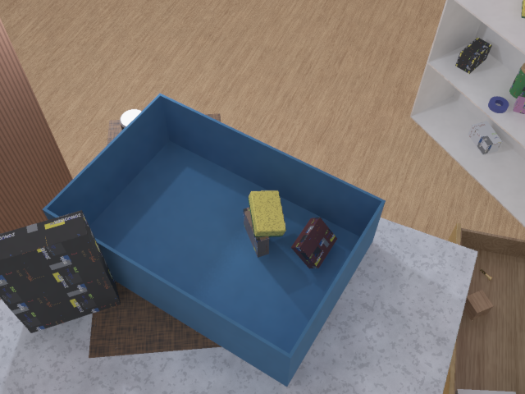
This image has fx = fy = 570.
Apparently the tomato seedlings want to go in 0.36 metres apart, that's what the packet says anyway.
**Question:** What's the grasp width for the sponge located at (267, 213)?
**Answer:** 0.07 metres

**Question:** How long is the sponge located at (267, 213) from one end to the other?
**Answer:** 0.11 metres

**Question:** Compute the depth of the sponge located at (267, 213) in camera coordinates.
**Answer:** 1.27 metres

